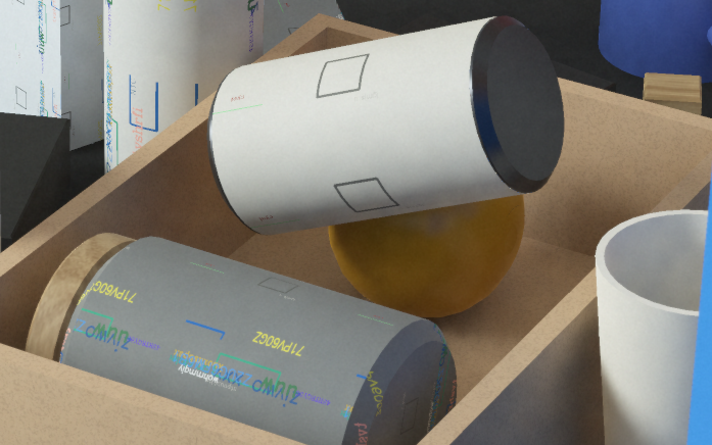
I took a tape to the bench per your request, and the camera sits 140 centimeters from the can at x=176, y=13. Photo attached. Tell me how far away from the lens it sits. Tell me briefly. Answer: It's 140 centimeters away.
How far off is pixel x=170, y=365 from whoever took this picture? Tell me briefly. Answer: 122 centimeters.
